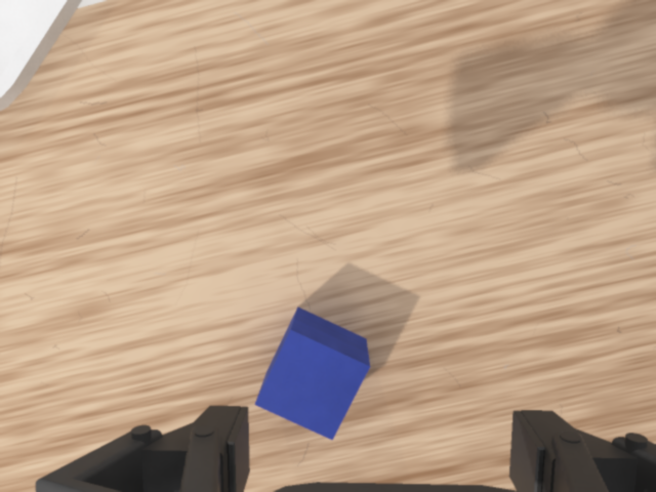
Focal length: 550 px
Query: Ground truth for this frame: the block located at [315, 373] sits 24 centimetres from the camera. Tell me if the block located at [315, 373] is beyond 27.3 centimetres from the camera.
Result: no
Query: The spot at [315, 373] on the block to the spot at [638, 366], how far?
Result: It comes to 16.6 centimetres.
